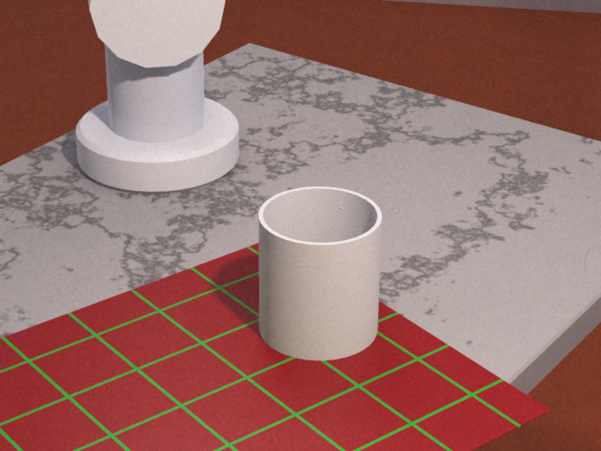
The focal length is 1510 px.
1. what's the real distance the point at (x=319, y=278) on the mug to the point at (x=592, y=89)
285.2cm.
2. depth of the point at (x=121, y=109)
126.8cm.
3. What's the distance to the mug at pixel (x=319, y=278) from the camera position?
101.5cm.
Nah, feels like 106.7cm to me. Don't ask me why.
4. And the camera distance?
101.5cm.
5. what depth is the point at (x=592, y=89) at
375.1cm.
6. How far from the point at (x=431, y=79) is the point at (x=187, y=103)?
258cm.
